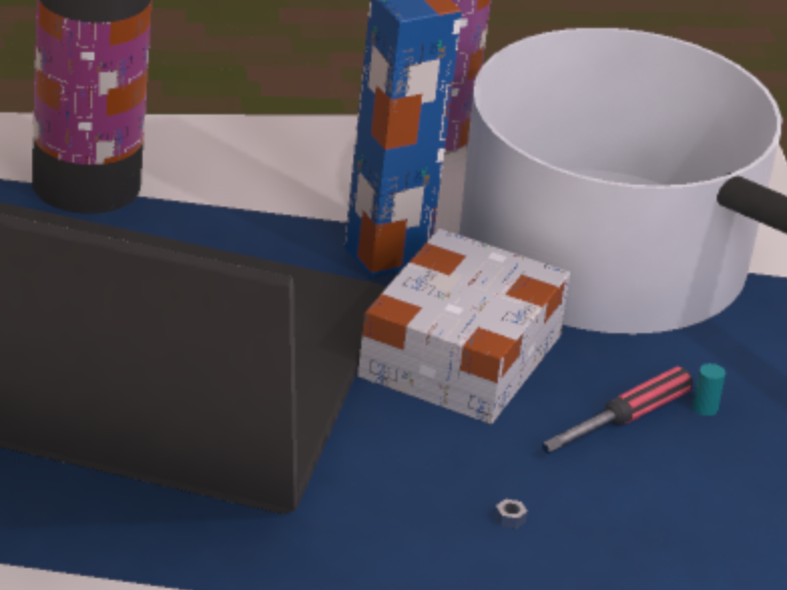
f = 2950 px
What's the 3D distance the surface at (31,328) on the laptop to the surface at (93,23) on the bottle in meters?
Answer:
0.31
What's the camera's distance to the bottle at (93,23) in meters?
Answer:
1.93
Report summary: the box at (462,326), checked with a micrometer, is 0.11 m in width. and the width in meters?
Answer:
0.11
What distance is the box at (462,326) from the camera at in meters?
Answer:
1.78
